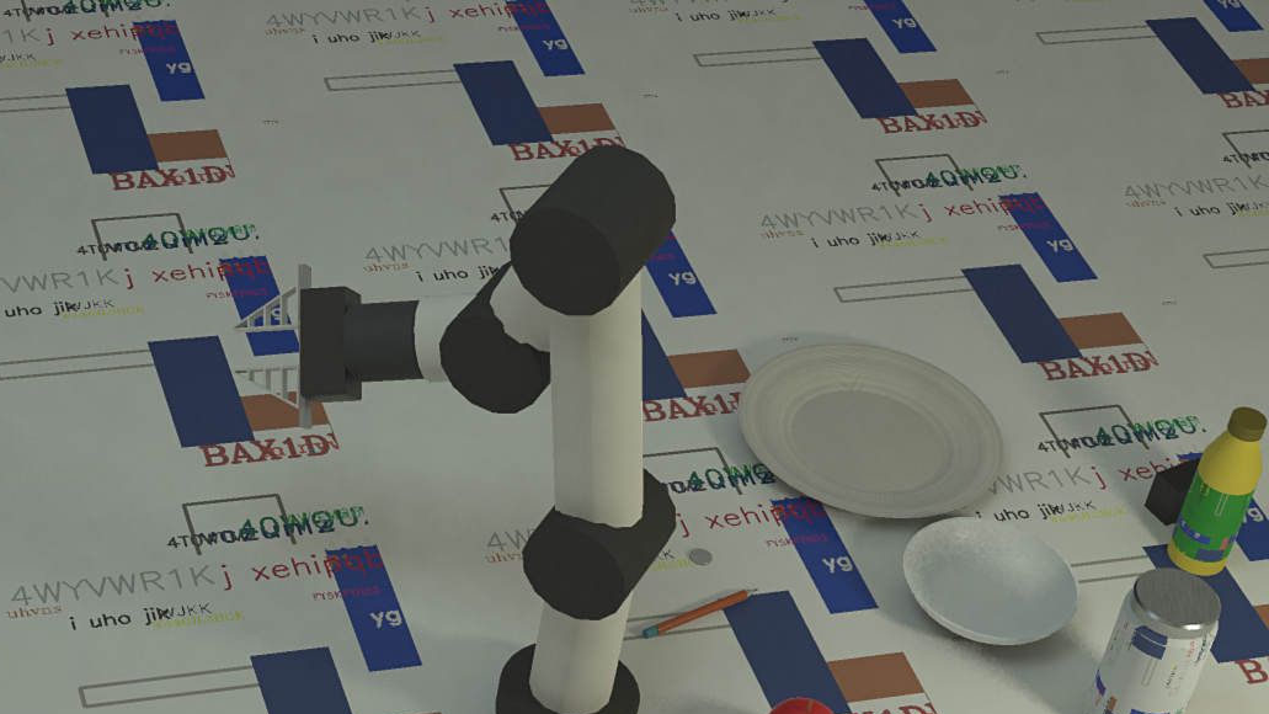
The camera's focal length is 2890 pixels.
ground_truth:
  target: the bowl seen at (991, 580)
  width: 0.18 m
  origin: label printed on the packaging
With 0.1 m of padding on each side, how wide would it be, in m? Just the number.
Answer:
0.38
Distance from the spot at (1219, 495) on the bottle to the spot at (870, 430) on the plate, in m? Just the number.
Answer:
0.38
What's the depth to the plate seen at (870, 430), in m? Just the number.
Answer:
3.14
